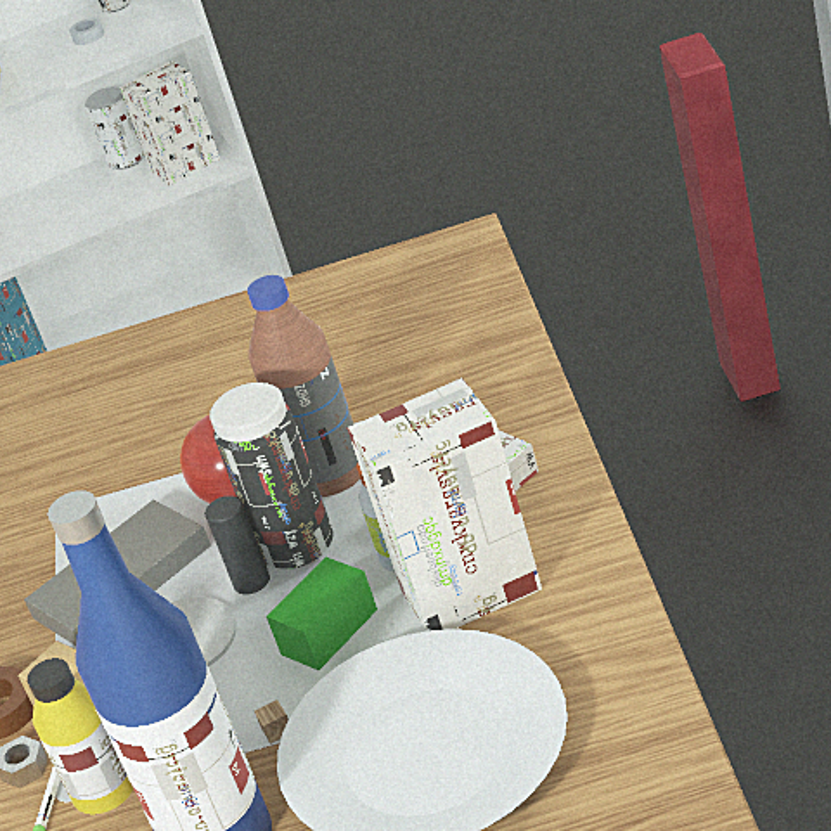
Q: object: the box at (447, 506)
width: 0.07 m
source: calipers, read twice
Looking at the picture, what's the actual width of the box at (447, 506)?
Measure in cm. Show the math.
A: True size ~ 7.0 cm (your figure)
There's nothing to calculate: the width is 7.0 cm.
